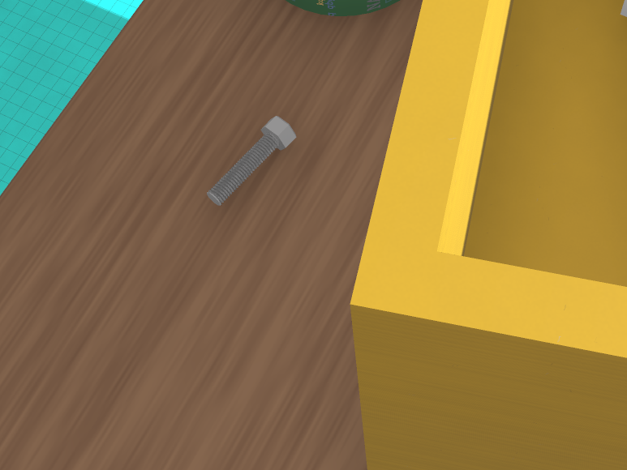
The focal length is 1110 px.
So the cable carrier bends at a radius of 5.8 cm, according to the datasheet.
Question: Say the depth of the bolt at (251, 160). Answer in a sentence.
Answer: The bolt at (251, 160) has a depth from the camera of 46.5 cm.

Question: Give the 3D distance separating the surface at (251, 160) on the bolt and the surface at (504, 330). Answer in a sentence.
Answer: The surface at (251, 160) on the bolt and the surface at (504, 330) are 27.2 cm apart.

